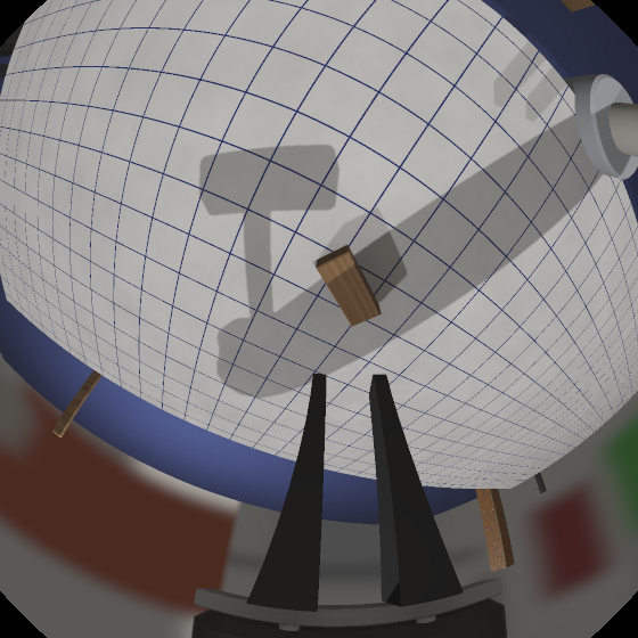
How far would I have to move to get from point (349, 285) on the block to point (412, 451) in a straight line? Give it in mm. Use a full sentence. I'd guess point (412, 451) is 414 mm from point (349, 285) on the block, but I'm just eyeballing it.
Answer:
Point (349, 285) on the block and point (412, 451) are 283 mm apart.
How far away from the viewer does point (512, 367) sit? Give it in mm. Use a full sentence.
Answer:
Along the camera's viewing axis, point (512, 367) is 220 mm out.
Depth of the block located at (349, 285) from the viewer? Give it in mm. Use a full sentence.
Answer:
In camera coordinates, the block located at (349, 285) has a depth of 165 mm.
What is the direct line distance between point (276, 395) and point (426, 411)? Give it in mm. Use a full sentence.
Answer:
The straight-line distance between point (276, 395) and point (426, 411) is 166 mm.
